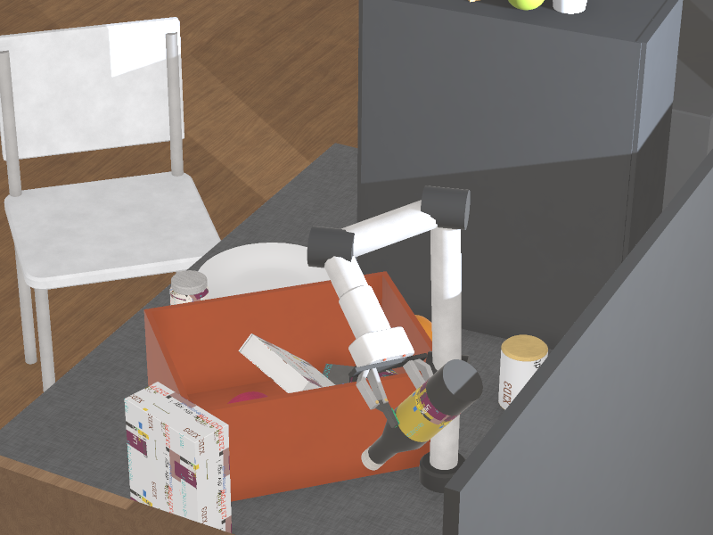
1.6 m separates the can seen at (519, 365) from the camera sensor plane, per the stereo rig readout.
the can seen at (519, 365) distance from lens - 1.6 m
